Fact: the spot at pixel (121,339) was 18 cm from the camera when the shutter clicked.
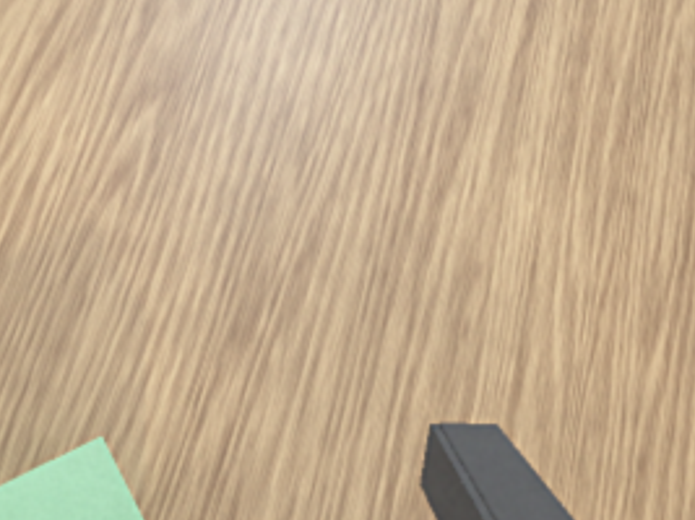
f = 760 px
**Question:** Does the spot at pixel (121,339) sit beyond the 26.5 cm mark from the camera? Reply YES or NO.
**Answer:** NO.

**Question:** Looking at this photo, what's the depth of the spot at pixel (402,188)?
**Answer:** 22.9 cm.

